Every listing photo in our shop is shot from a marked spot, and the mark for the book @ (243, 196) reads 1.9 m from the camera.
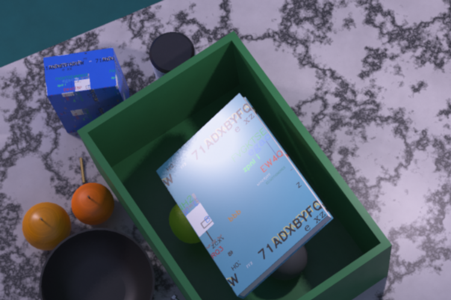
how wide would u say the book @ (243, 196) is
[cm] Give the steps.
Depth = 190.0 cm (given)
Edge pixels: (194, 230), (290, 160)
Size in the image = sqrt((290 - 194)^2 + (230 - 160)^2) = 119 px
Focal length ≈ 1390 px
Physical size = depth * size in the image / focal length = 190.0 * 119 / 1390 = 16.3 cm
